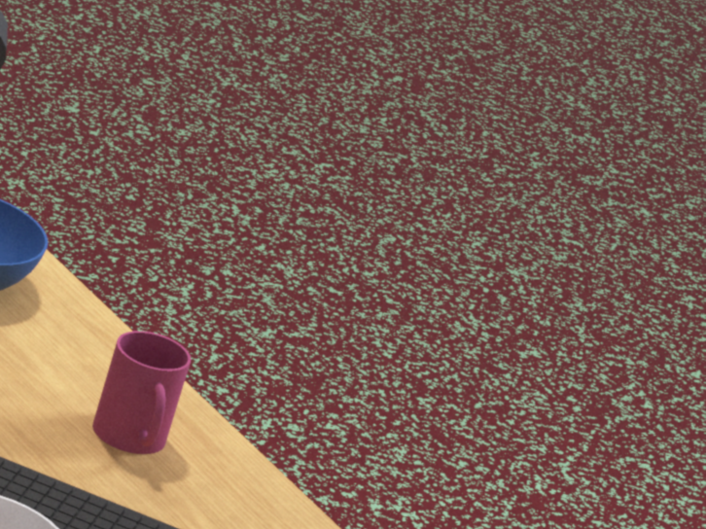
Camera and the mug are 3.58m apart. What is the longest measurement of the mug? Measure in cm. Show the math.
Distance from the camera ≈ 358.0 cm, as given
Endpoints: (123, 451), (158, 334)
Apparent span = √((158 - 123)² + (451 - 334)²) = 122 px
Focal length ≈ 4000 px
Actual span = distance from the camera × apparent span / focal length = 358.0 × 122 / 4000 = 10.9 cm
